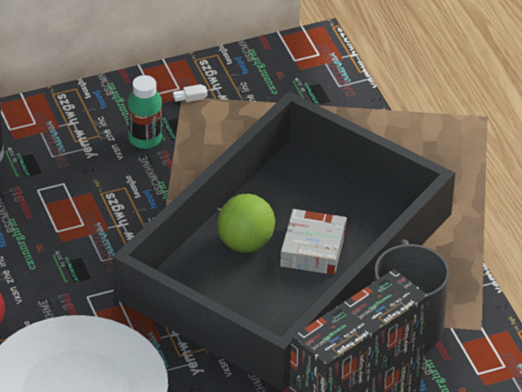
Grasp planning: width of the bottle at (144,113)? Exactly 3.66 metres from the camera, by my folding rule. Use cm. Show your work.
Depth = 366.0 cm (as stated)
Opposite edges: (128, 112), (161, 112)
Span in pixels = 161 - 128 = 33 px
Focal length ≈ 2790 px
True span = depth × span in pixels / focal length = 366.0 × 33 / 2790 = 4.3 cm
